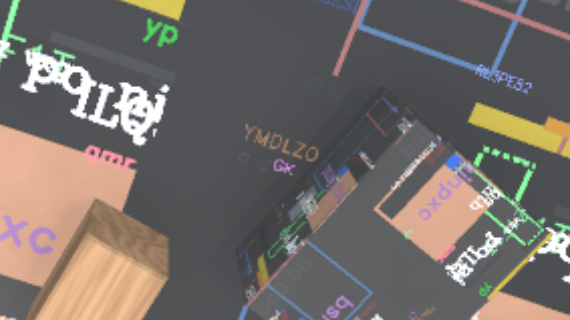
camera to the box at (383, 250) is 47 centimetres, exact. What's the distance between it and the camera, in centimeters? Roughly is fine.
47 centimetres.
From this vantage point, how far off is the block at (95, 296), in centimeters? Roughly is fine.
48 centimetres.
